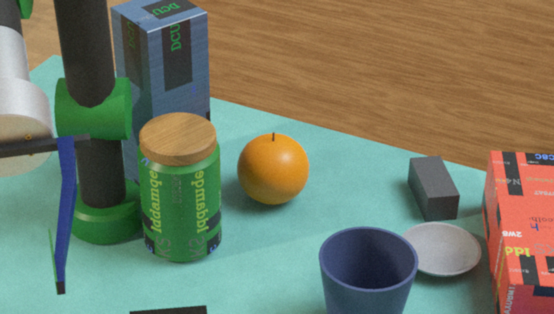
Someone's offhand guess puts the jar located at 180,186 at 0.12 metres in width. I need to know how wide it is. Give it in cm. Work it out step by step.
Depth ≈ 93.3 cm
Edges: (139, 188), (220, 186)
Span in the image = √((220 - 139)² + (188 - 186)²) = 81 px
Focal length ≈ 1000 px
True span = depth × span in the image / focal length = 93.3 × 81 / 1000 = 7.6 cm
